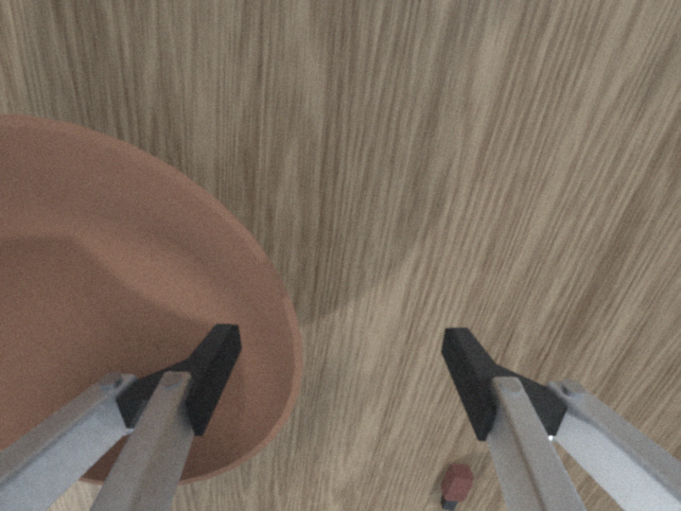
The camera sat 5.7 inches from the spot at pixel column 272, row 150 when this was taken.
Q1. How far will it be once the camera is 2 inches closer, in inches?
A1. 3.7 inches

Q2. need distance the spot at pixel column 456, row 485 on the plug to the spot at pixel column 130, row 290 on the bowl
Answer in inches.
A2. roughly 9.8 inches

